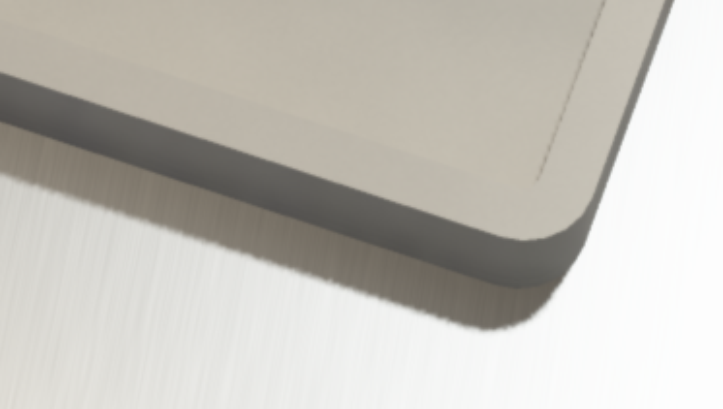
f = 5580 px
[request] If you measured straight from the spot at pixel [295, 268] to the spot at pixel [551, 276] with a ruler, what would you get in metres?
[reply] around 0.033 m
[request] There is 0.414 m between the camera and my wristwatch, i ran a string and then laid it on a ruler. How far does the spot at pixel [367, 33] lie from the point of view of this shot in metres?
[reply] around 0.721 m
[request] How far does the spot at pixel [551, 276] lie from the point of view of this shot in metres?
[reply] around 0.709 m
